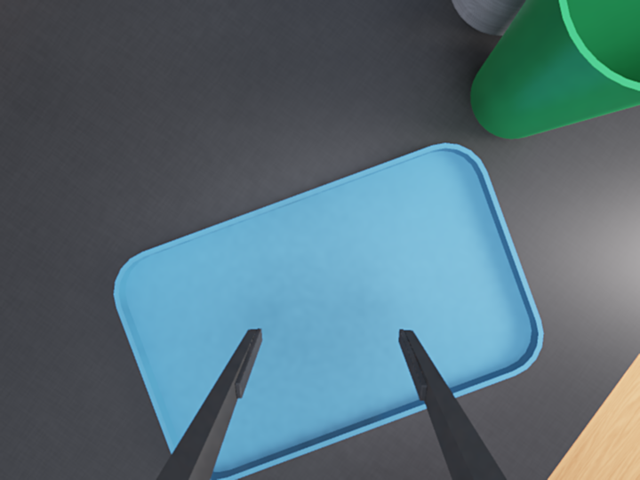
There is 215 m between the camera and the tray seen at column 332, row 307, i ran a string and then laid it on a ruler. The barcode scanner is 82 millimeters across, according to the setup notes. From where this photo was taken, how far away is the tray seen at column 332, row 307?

215 m can't be right. It looks like about 215 millimeters.

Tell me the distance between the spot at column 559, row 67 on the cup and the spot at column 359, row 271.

154 millimeters

